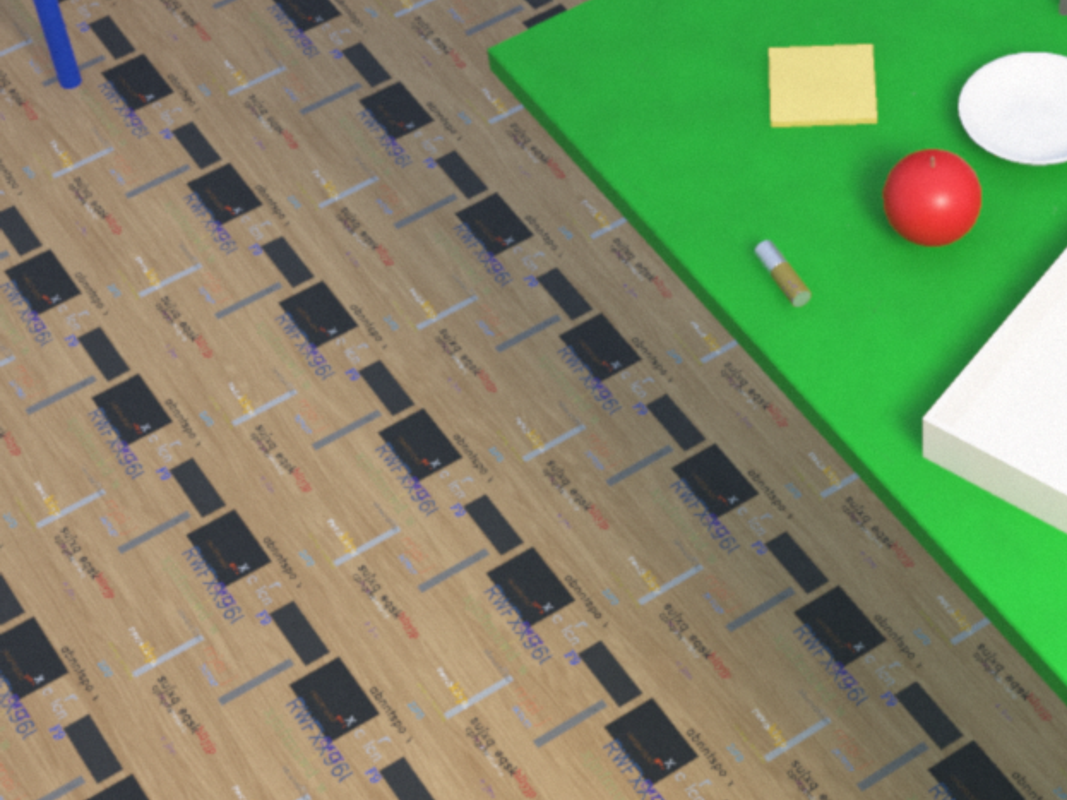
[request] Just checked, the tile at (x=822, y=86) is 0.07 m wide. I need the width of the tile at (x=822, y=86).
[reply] From what you told me, 0.07 m.
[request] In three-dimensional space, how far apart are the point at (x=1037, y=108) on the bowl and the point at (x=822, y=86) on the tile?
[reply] I get 0.15 m.
